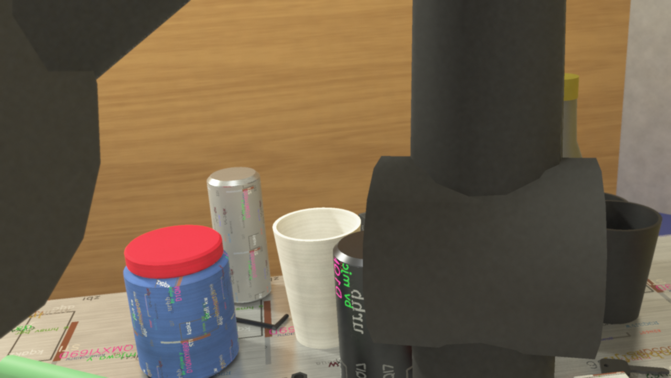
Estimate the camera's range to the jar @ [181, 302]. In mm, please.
555

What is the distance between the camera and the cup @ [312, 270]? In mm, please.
588

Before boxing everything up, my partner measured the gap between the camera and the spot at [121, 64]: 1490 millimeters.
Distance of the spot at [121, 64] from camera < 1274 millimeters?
no

